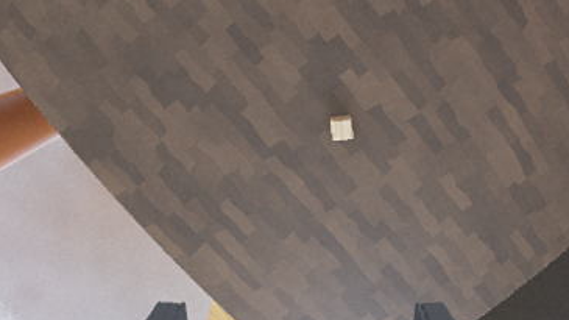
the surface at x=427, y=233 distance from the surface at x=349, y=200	8 cm
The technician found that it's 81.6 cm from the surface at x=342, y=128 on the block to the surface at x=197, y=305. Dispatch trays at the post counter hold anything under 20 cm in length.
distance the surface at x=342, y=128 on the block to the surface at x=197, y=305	81.6 cm
